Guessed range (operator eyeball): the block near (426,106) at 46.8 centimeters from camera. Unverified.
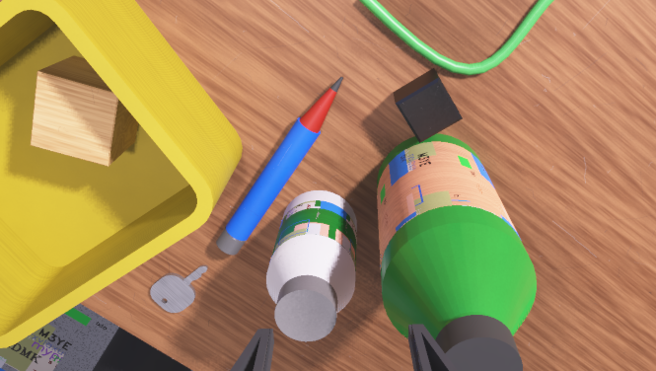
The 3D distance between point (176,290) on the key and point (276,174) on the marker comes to 11.6 centimeters.
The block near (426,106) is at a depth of 31.5 centimeters.
